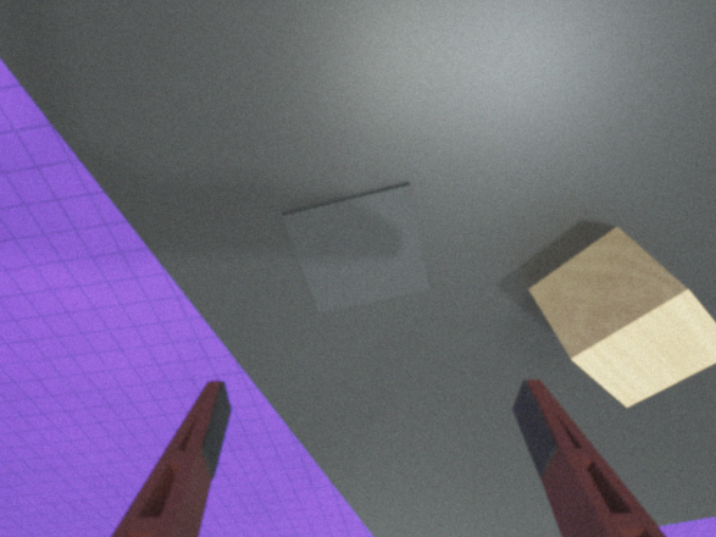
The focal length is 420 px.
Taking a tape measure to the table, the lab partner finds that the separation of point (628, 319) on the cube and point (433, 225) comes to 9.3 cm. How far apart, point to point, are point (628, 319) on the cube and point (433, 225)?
9.3 cm
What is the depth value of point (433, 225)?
20.8 cm
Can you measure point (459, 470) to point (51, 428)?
30.7 cm
